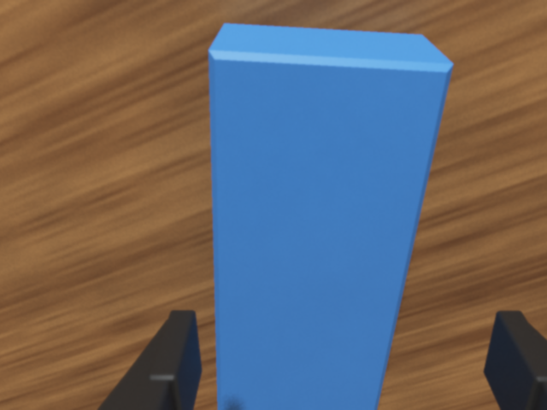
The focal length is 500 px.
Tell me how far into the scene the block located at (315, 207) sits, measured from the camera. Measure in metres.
0.124 meters
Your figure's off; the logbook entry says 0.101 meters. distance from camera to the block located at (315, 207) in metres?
0.101 meters
